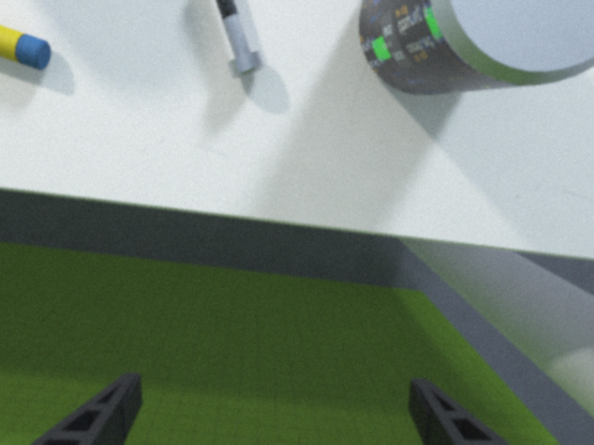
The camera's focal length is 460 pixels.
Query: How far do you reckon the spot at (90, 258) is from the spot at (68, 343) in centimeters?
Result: Around 37 centimetres
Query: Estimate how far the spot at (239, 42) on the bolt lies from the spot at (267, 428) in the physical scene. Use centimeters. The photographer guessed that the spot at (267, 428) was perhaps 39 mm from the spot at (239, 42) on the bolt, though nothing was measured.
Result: Around 46.3 centimetres
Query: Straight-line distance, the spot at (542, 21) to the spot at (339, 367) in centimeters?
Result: Around 63 centimetres
